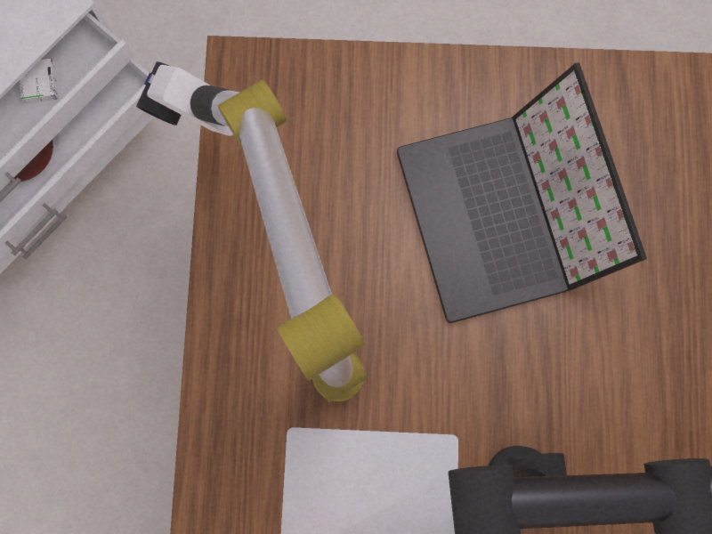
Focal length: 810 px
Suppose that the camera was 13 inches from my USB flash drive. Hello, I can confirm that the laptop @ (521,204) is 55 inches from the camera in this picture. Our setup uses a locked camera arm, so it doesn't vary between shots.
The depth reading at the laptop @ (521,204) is 55 inches.
